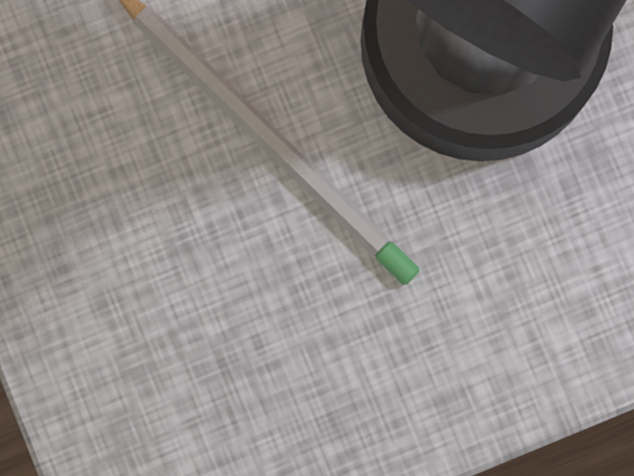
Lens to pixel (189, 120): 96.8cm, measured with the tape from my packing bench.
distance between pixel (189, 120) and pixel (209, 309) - 8.2cm.
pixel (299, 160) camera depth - 95.7cm.
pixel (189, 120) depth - 96.8cm.
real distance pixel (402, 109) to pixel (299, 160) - 5.5cm.
